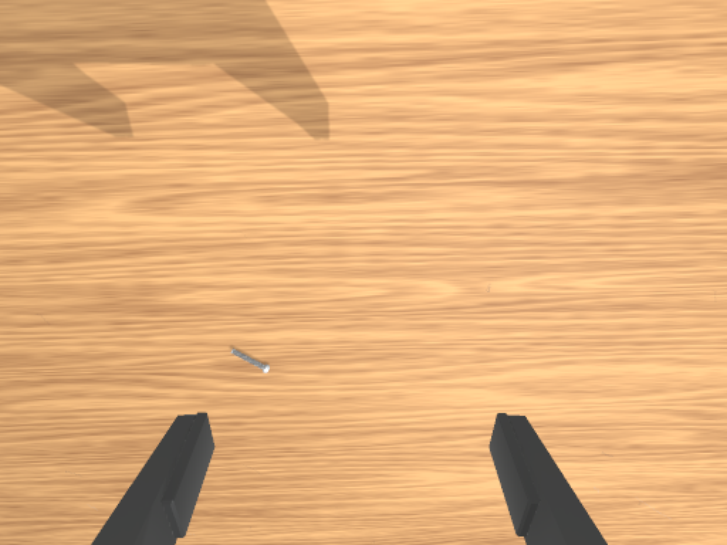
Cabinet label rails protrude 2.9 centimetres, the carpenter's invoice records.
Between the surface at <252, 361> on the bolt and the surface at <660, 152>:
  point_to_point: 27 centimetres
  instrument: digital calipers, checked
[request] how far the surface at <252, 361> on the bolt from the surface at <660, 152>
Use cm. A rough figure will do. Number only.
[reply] 27
